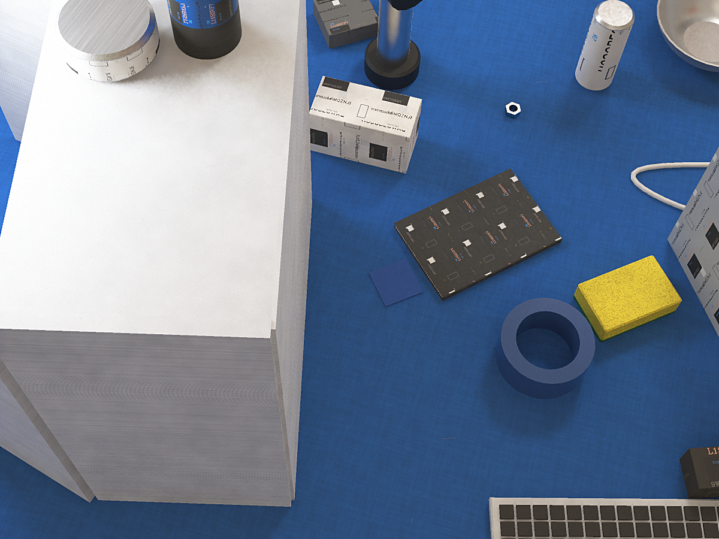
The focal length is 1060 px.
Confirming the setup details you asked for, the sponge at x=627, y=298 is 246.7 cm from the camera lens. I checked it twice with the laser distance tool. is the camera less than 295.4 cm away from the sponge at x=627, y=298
Yes.
